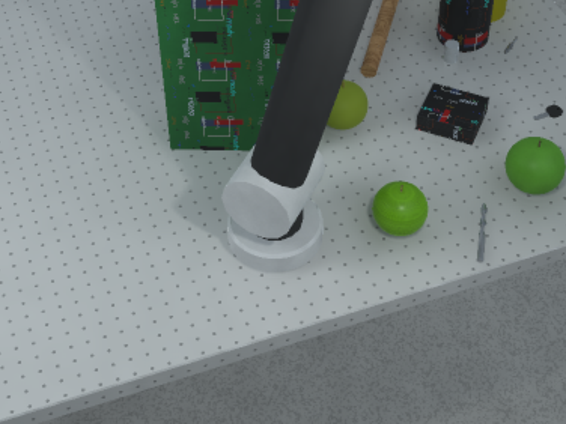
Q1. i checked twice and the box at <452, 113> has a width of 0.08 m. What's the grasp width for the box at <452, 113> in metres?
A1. 0.08 m

